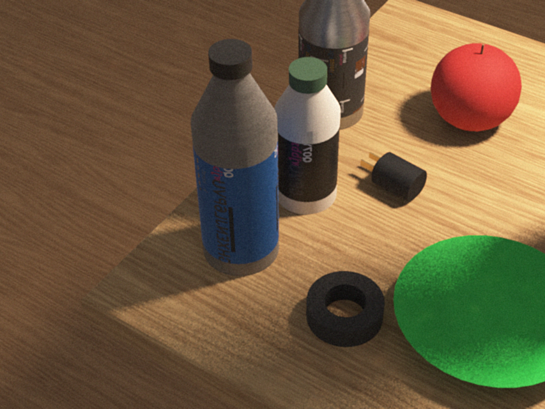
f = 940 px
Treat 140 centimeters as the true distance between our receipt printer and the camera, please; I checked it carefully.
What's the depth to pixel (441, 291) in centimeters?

74.6 centimeters

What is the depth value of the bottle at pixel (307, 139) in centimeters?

75.4 centimeters

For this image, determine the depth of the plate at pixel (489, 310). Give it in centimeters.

73.3 centimeters

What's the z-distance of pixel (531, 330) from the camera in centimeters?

71.9 centimeters

